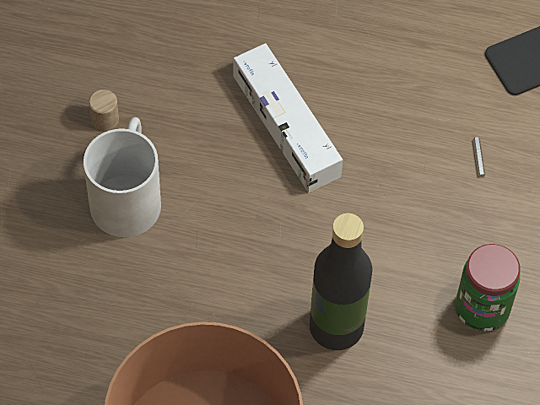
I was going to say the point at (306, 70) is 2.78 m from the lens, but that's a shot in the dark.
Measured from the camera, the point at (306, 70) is 2.18 m away.
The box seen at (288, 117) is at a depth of 2.1 m.
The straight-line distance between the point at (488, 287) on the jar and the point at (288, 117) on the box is 0.32 m.
